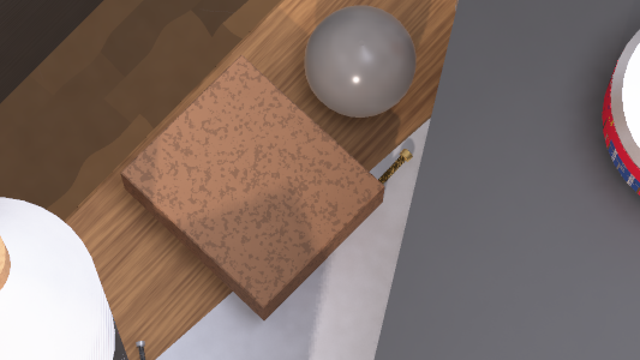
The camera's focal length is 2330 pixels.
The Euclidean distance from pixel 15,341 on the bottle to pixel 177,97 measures 1.059 m.
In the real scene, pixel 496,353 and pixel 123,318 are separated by 0.298 m, point to point.
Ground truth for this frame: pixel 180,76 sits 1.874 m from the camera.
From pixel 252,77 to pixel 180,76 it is 0.753 m.
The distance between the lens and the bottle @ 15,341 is 0.862 m.
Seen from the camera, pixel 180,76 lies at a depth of 1.874 m.
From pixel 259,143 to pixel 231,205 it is 0.034 m.
